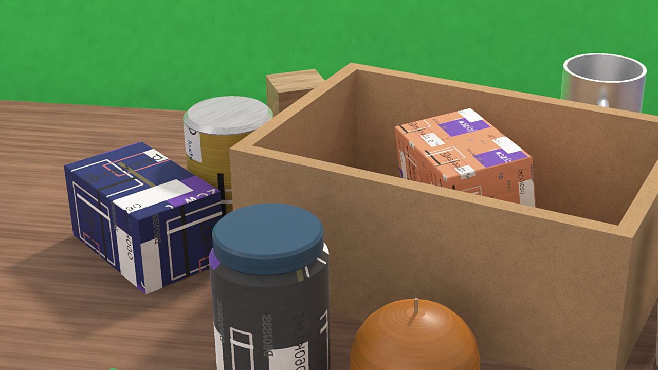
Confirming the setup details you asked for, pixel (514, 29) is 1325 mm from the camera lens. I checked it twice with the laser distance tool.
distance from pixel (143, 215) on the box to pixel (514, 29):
645 mm
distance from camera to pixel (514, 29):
1325 mm
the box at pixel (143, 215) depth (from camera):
837 mm
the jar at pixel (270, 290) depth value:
674 mm
